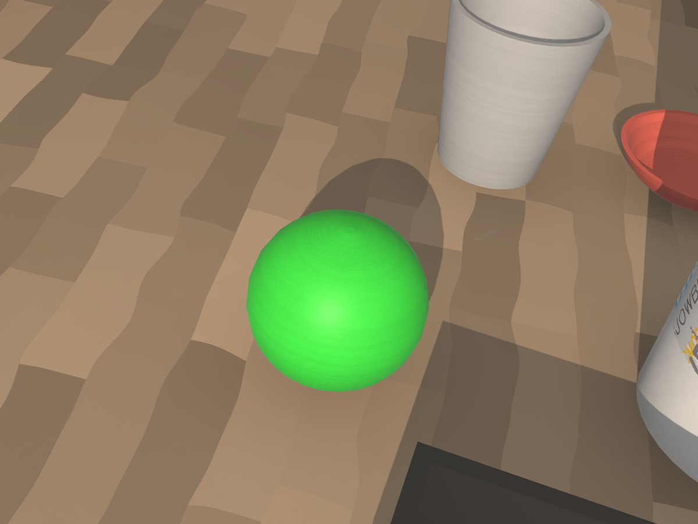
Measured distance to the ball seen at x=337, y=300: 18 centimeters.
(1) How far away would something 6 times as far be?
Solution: 108 centimeters
